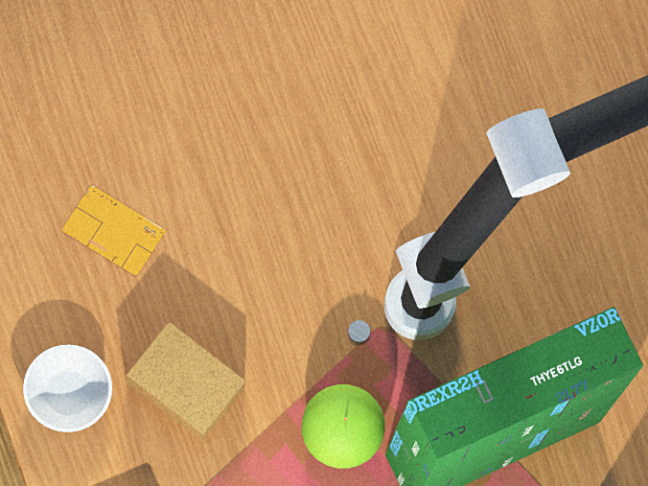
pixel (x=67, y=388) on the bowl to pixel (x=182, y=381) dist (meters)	0.12
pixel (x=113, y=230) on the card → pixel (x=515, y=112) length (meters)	0.41
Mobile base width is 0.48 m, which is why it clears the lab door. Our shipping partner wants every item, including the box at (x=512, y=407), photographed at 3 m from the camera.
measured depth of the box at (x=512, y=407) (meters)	3.02
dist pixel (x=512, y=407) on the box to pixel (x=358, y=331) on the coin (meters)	0.35
